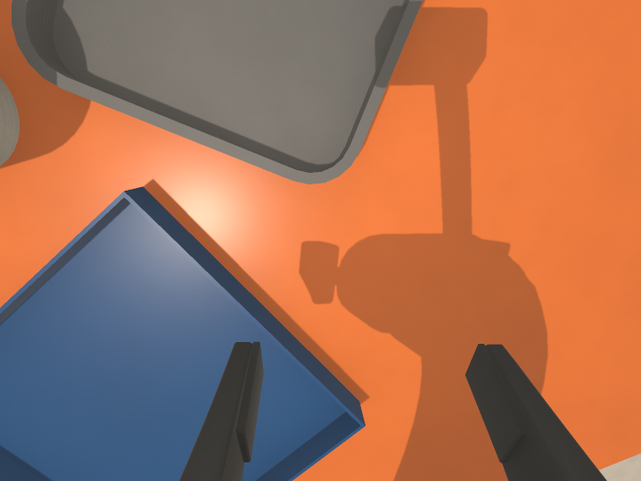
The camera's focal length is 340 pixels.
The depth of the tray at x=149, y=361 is 20.1 centimetres.
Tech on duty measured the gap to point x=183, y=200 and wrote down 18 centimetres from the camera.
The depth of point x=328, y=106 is 17.1 centimetres.
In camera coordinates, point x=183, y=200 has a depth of 18 centimetres.
